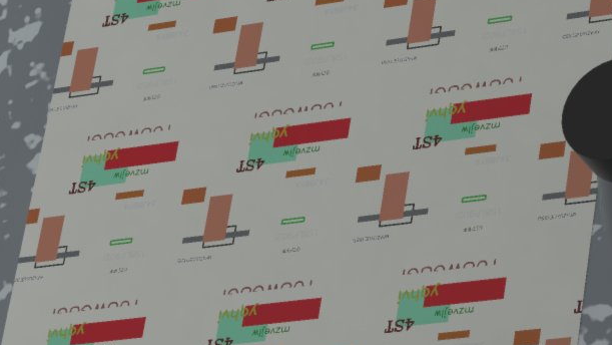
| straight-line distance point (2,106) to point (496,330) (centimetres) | 22.8 |
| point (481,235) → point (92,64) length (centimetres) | 17.9 |
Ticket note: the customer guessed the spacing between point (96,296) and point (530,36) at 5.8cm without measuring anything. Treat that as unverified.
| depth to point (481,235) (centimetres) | 119.5 |
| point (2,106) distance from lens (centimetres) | 132.2 |
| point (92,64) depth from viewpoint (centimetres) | 131.1 |
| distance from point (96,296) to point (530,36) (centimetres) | 16.4 |
